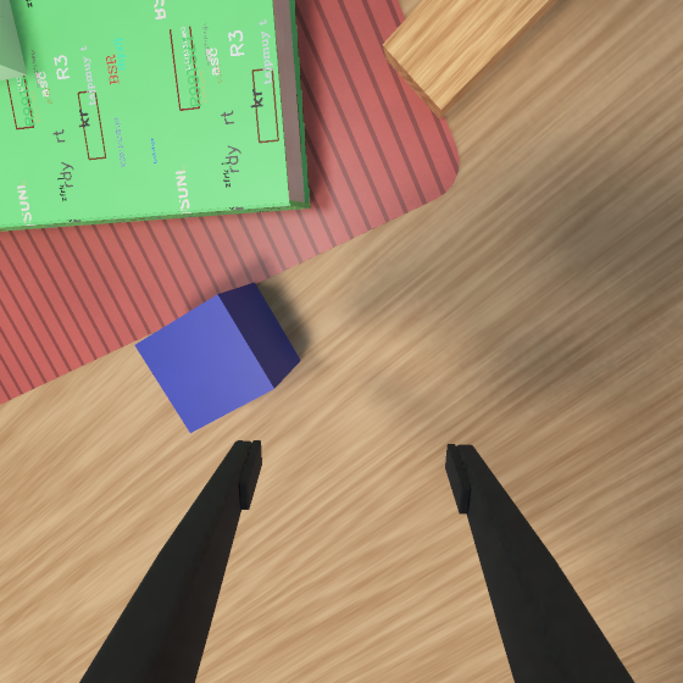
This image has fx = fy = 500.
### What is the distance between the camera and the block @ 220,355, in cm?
It's about 19.1 centimetres away.

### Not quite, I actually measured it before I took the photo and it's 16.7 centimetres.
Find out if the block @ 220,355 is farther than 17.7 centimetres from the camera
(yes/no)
no

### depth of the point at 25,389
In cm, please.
22.7 centimetres.

